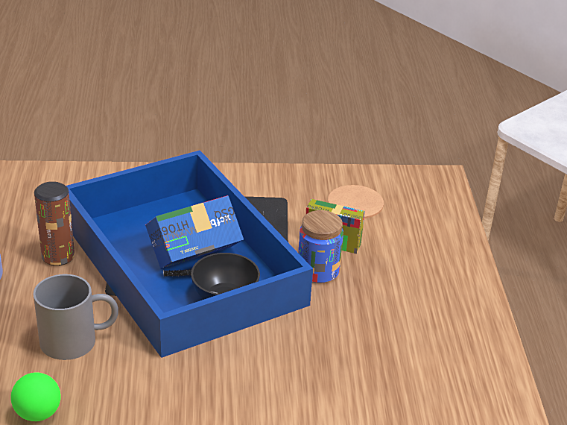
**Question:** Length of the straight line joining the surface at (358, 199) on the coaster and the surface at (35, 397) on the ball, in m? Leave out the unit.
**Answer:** 0.74

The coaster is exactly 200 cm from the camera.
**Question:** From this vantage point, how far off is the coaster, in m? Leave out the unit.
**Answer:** 2

